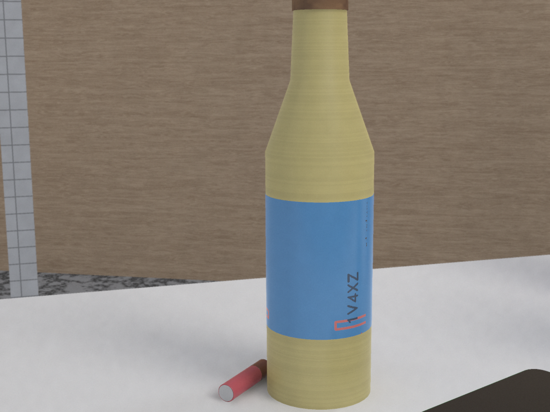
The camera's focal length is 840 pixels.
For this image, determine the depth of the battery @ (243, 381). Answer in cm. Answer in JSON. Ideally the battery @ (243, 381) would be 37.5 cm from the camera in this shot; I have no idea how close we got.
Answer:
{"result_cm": 47.7}
